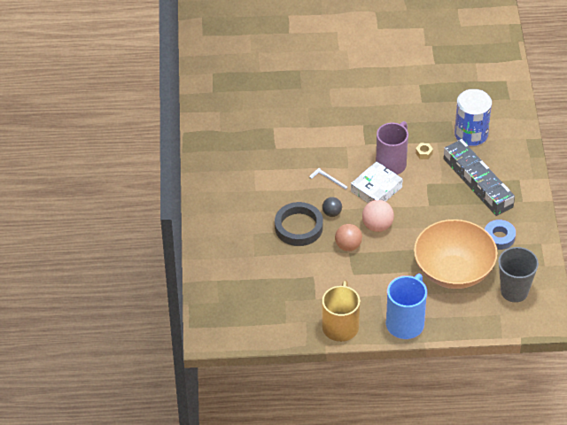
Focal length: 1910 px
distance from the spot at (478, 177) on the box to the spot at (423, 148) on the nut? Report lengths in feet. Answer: 0.5 feet
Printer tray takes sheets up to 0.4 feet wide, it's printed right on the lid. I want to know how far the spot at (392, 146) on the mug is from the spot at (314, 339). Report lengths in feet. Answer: 1.6 feet
